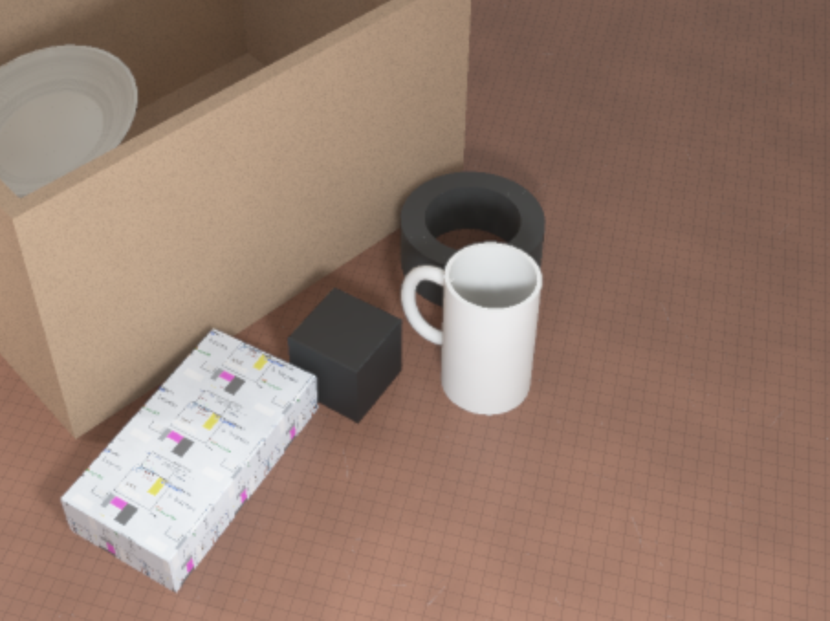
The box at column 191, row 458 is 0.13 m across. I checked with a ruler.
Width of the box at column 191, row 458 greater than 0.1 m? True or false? true
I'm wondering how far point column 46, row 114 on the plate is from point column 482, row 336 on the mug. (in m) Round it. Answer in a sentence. I get 0.55 m.
